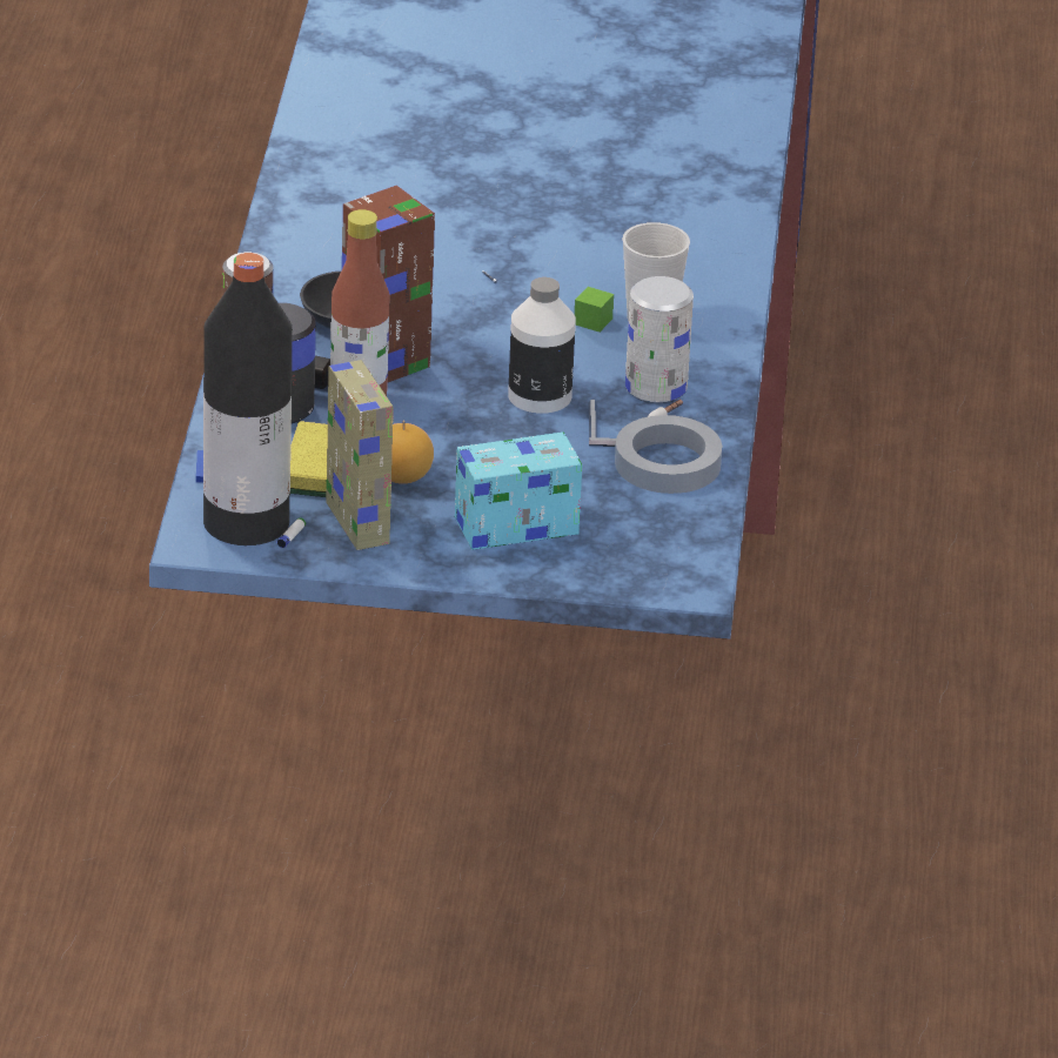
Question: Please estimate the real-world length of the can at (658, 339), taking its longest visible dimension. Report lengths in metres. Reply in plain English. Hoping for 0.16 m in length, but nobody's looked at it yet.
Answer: Somewhere around 0.13 m.

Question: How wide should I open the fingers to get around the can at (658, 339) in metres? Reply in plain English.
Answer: I'd estimate 0.06 m.

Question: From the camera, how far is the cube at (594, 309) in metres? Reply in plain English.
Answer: The depth is 5.62 m.

